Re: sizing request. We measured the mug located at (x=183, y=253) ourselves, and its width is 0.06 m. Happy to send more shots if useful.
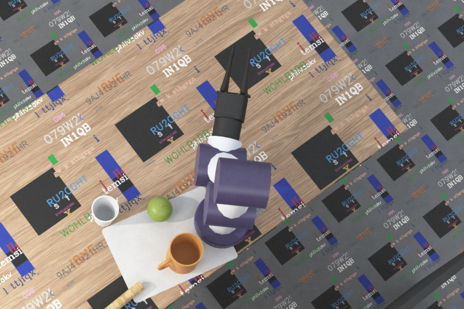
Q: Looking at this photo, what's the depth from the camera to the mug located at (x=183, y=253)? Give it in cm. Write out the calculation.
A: Physical span = 6.0 cm, as given
Edge pixels: (168, 248), (197, 263)
Span in pixels = √((197 - 168)² + (263 - 248)²) = 33 px
Focal length ≈ 1240 px
Depth = focal length × physical span / span in pixels = 1240 × 6.0 / 33 = 225.5 cm
